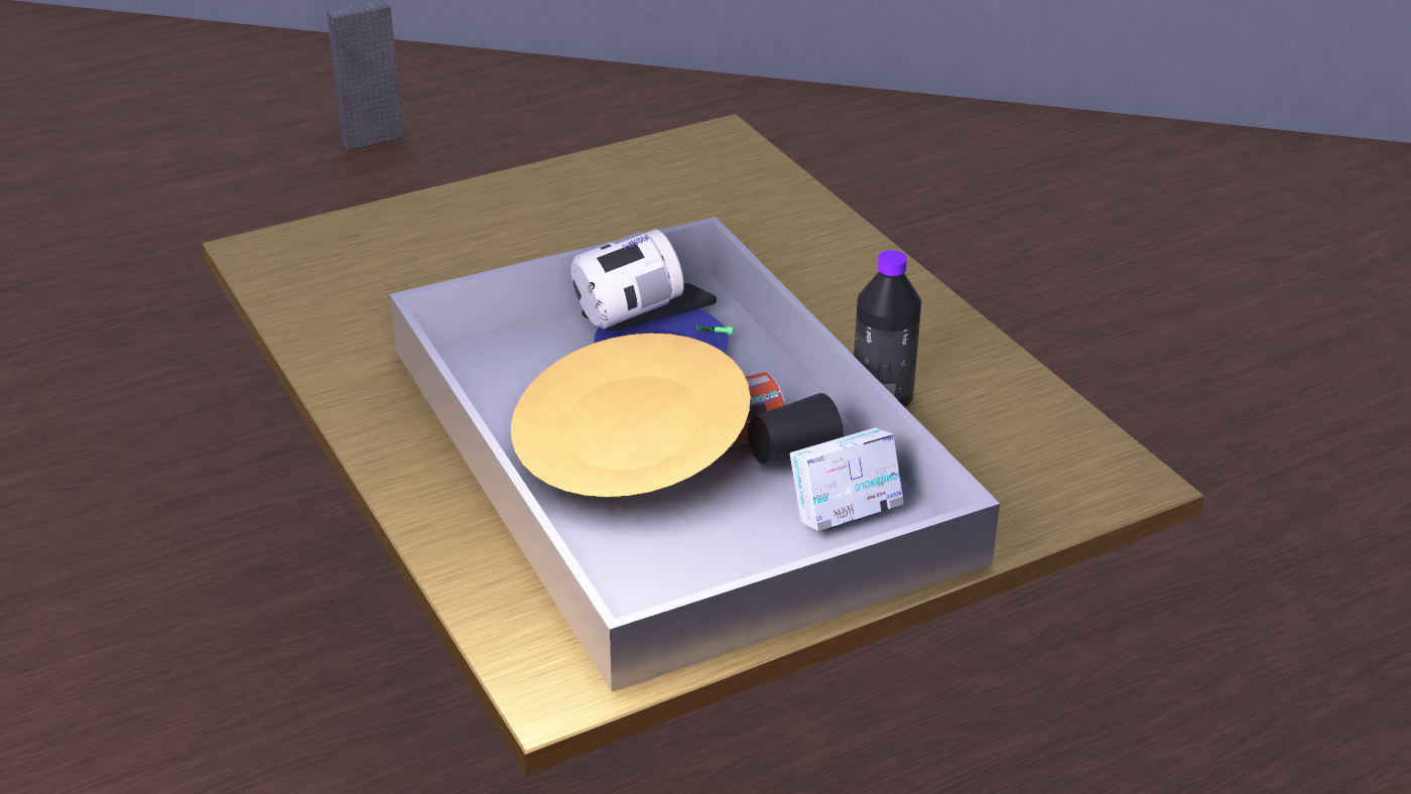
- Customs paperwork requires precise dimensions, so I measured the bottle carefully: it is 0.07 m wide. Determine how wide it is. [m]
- The width of the bottle is 0.07 m.
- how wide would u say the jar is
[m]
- Width-wise, the jar comes in at 0.09 m.
